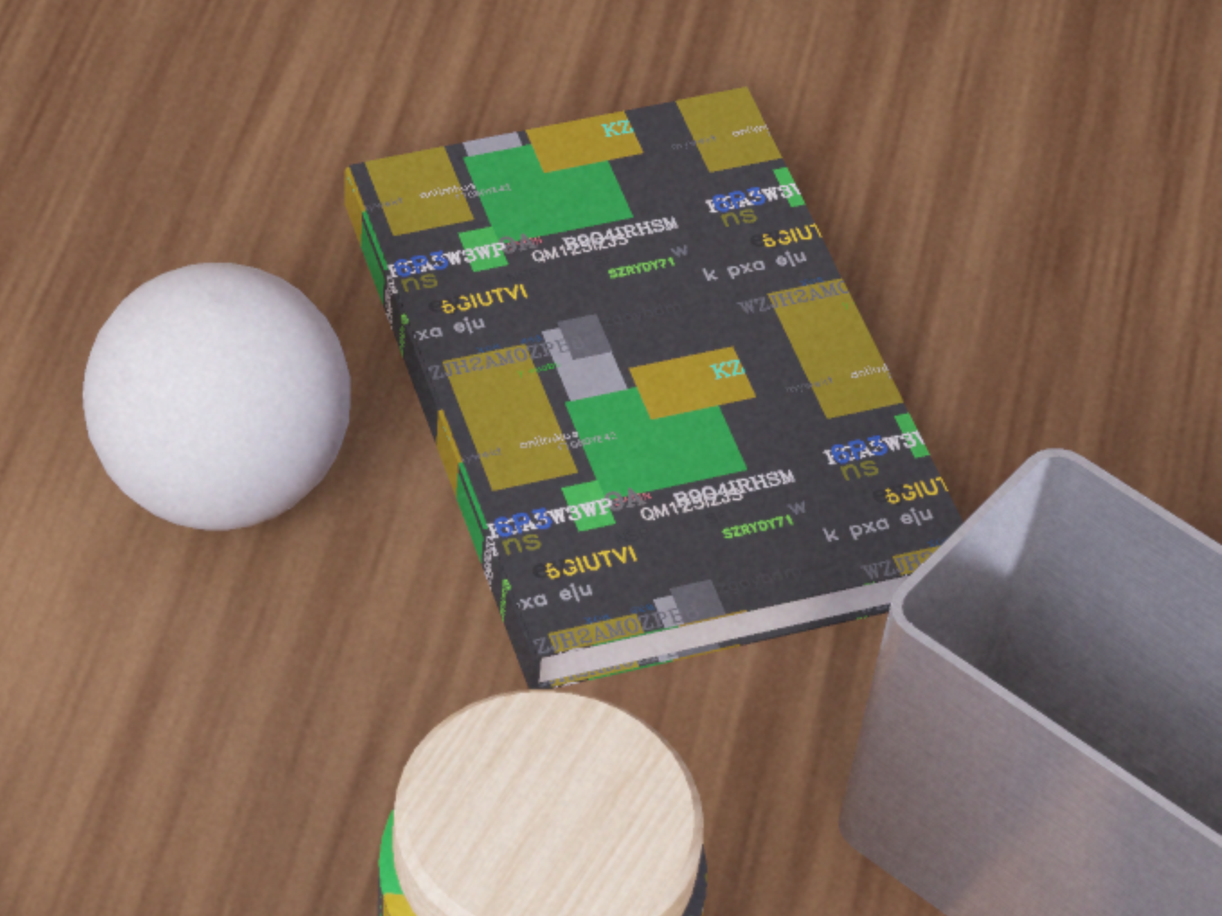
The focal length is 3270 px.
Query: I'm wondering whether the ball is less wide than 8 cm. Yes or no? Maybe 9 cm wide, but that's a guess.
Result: Yes.
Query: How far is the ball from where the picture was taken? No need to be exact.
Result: 79 cm.
